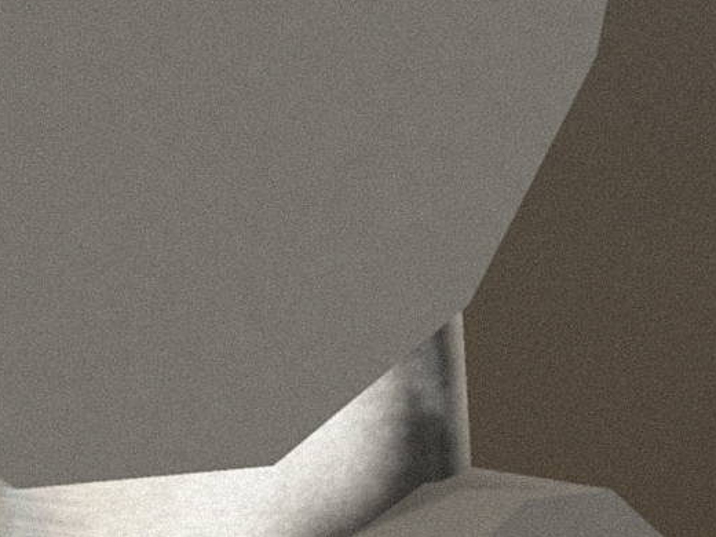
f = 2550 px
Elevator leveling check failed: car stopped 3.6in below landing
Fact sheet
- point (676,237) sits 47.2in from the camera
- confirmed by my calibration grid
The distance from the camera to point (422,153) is 9.2in.
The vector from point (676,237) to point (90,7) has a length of 40.1in.
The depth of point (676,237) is 47.2in.
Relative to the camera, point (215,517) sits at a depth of 18.4in.
